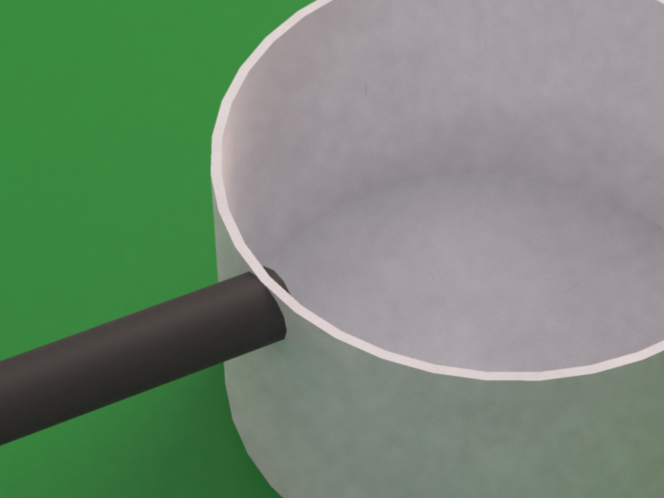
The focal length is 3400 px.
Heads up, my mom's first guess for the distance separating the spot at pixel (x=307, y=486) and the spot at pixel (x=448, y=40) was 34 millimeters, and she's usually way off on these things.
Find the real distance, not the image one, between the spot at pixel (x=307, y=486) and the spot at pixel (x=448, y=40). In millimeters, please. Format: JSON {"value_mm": 154}
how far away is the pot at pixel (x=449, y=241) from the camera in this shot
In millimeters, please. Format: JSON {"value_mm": 1086}
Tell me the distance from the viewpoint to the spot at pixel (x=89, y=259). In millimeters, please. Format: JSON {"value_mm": 1086}
